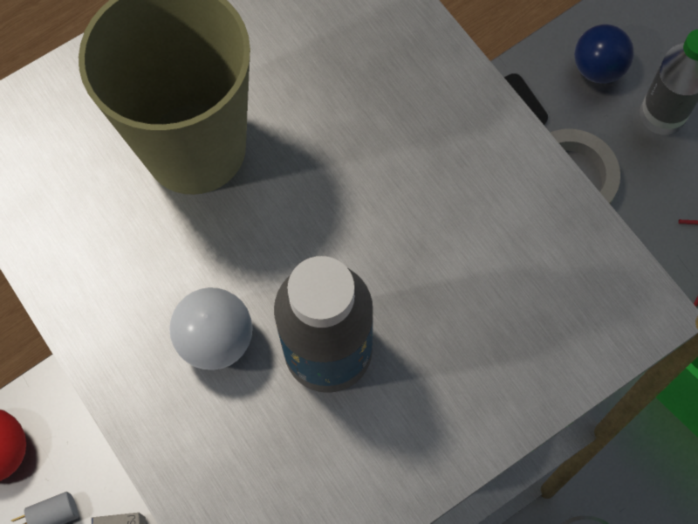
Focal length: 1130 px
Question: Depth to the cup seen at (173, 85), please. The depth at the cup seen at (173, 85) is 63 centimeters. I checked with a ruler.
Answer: 63 centimeters

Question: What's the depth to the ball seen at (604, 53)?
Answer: 125.1 centimeters

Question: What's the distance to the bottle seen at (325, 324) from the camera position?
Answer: 50.8 centimeters

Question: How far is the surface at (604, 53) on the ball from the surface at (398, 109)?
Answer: 66.9 centimeters

